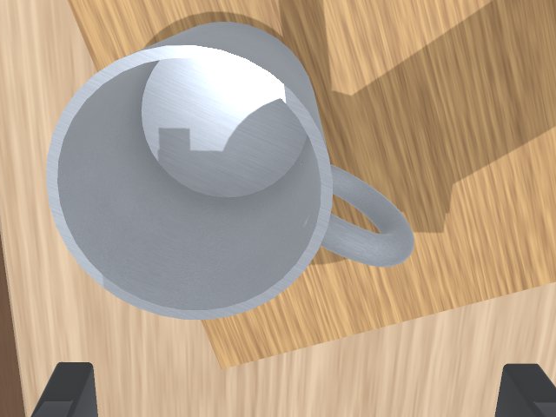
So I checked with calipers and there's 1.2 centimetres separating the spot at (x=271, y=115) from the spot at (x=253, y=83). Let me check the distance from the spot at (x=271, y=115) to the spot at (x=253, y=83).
1.2 centimetres
